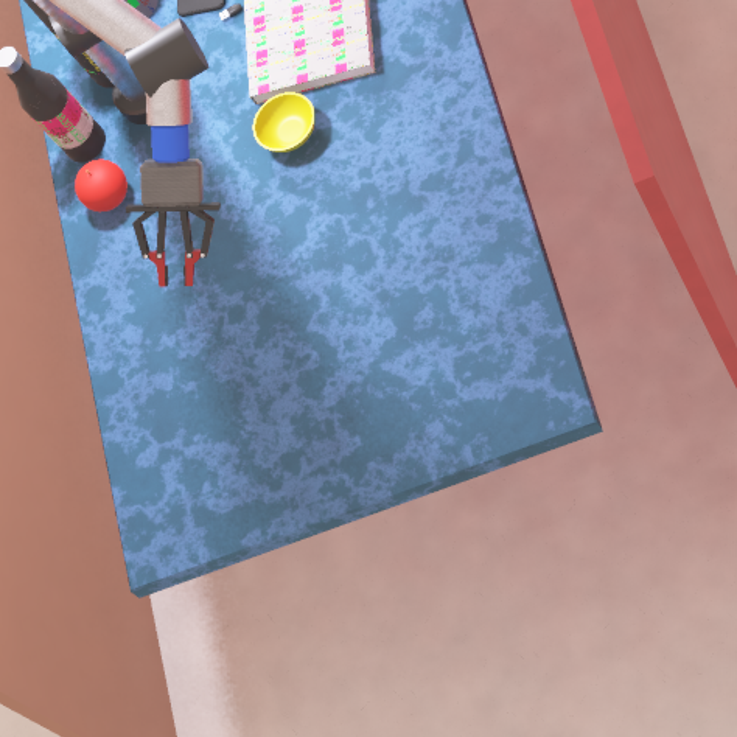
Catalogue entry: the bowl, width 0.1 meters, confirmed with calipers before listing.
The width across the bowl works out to 0.1 meters.
